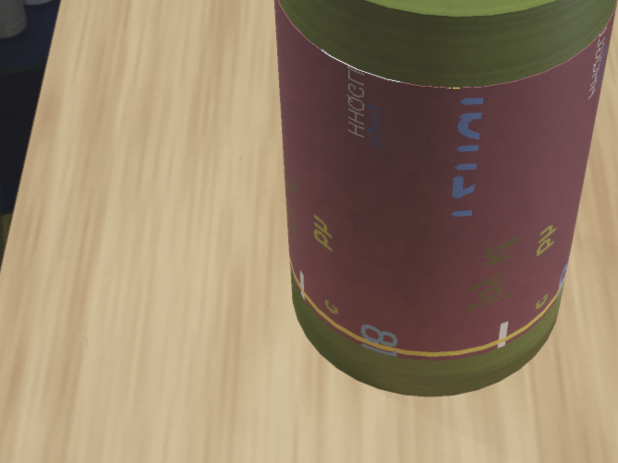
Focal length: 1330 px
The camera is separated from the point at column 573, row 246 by 344 millimetres.
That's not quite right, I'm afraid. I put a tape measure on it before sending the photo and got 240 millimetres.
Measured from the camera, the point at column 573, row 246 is 240 millimetres away.
